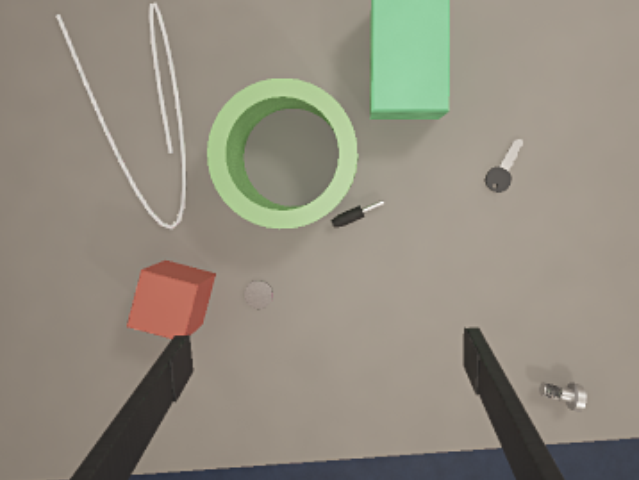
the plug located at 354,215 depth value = 0.334 metres
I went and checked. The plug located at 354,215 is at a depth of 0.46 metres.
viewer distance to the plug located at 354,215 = 0.46 metres
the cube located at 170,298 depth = 0.444 metres
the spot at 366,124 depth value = 0.459 metres
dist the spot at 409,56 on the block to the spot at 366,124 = 0.089 metres
